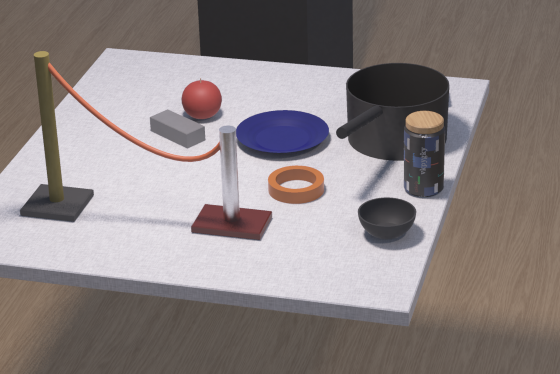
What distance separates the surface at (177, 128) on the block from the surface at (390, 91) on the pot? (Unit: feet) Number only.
1.4
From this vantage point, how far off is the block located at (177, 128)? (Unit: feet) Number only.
10.6
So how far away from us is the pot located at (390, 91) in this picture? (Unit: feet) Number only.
10.8
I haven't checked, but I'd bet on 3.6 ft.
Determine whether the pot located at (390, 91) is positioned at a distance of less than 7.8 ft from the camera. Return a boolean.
false
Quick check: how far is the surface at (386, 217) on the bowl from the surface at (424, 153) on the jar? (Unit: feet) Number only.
0.5
